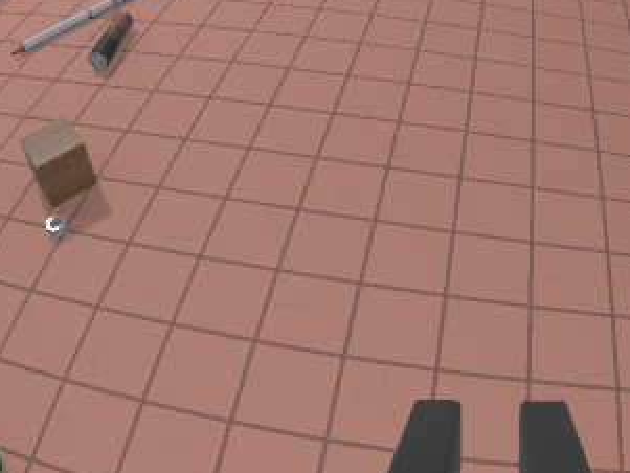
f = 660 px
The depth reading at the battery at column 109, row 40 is 40.3 centimeters.
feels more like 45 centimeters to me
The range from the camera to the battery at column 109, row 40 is 40.3 centimeters.
